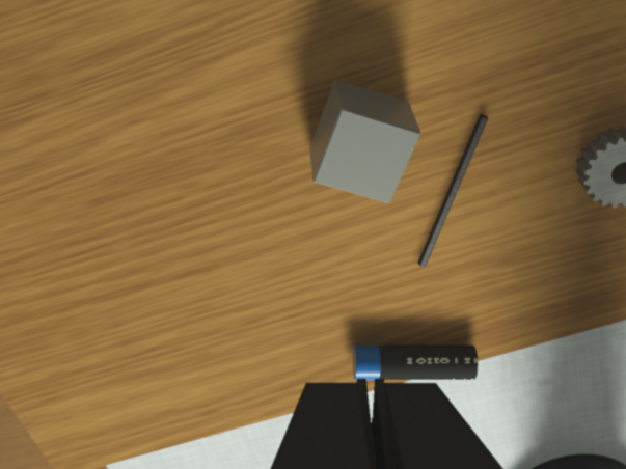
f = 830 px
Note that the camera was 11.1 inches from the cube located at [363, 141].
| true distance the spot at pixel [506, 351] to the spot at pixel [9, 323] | 8.4 inches |
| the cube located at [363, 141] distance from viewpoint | 11.1 inches |
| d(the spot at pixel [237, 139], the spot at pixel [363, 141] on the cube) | 2.1 inches |
